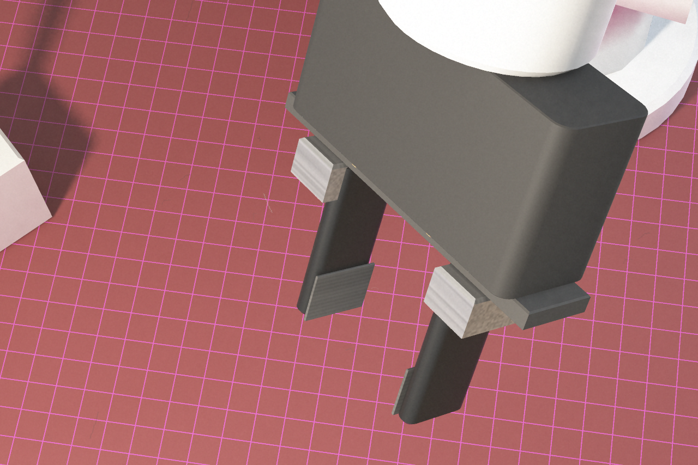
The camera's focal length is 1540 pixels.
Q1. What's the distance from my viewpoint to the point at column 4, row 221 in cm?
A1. ~81.4 cm

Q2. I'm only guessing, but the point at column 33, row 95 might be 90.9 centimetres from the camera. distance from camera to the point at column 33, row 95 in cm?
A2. ~87.7 cm

